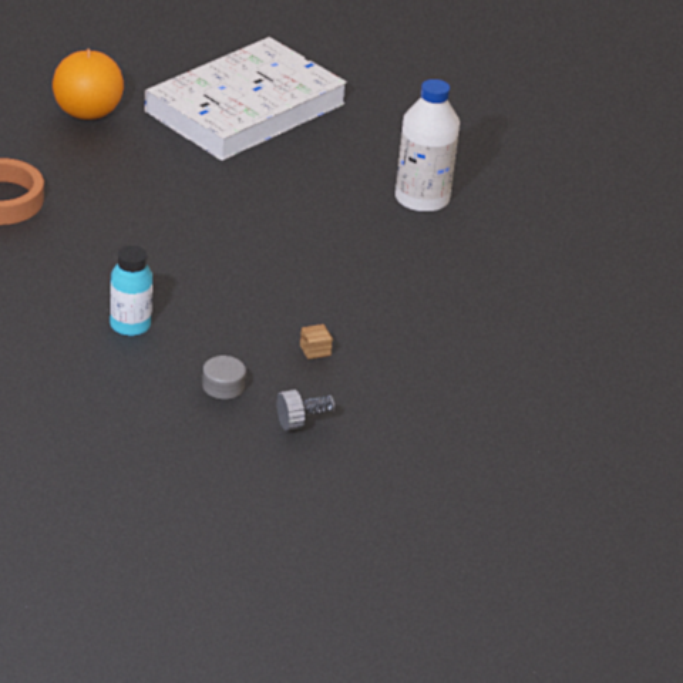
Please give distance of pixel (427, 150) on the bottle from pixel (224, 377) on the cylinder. 41 centimeters.
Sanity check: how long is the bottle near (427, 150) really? 15 centimeters.
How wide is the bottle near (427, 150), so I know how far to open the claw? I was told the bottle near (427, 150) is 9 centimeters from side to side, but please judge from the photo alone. 6 centimeters.
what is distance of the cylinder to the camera 225 centimeters.
